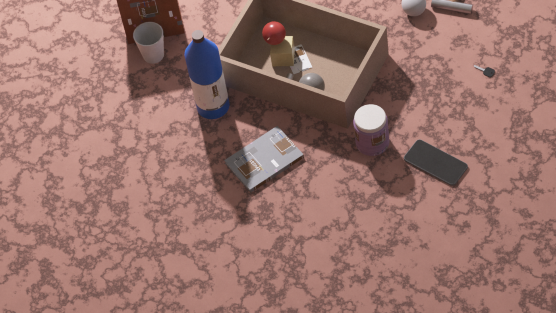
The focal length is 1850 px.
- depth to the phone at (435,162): 473 centimeters
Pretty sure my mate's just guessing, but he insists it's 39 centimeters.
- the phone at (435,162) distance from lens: 473 centimeters
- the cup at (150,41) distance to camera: 502 centimeters
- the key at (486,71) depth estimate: 488 centimeters
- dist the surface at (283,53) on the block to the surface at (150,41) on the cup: 38 centimeters
